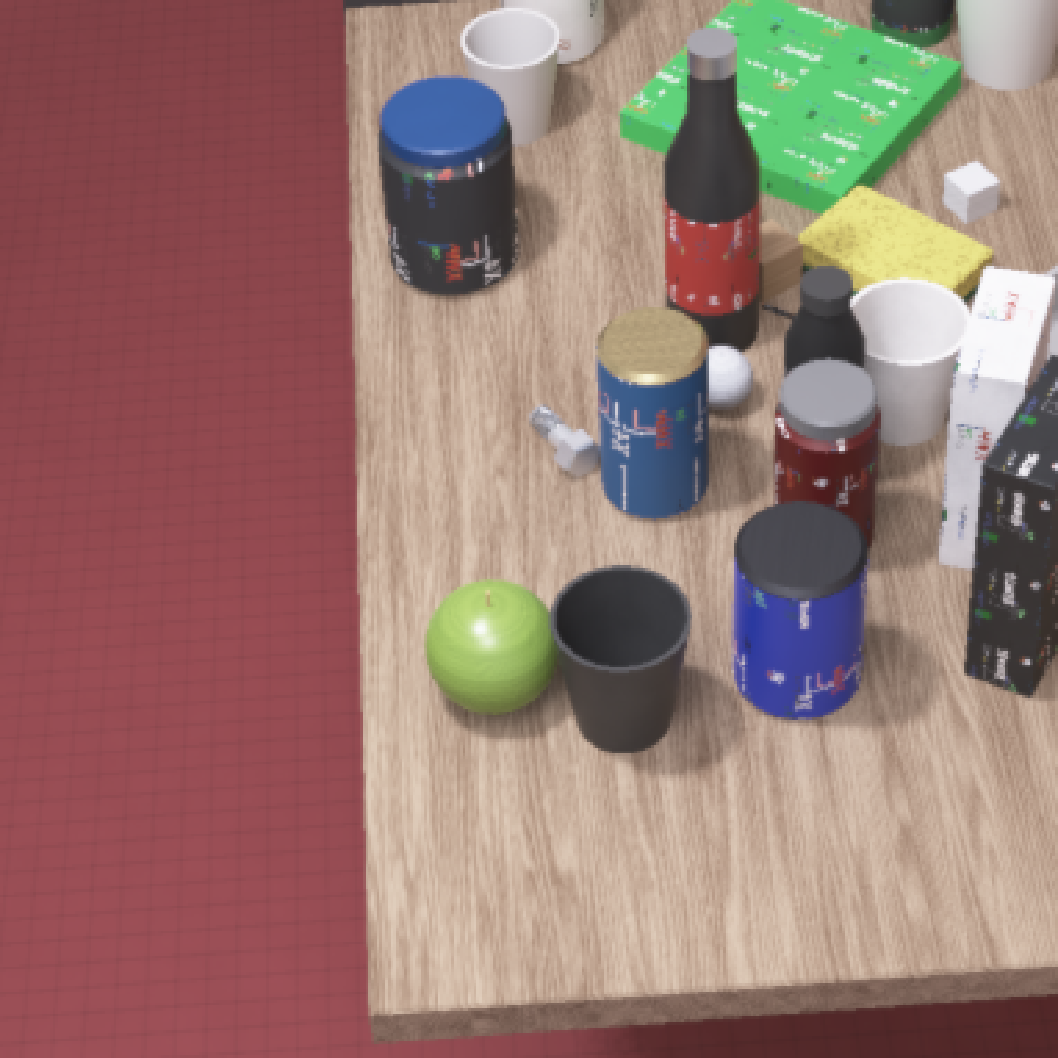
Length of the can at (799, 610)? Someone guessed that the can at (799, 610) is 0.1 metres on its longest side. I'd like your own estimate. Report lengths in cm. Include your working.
Depth: about 164.8 cm
Endpoints: (801, 502), (801, 718)
Apparent span = 718 - 502 = 216 px
Focal length: about 2940 px
Actual span = depth * apparent span / focal length = 164.8 * 216 / 2940 = 12.1 cm
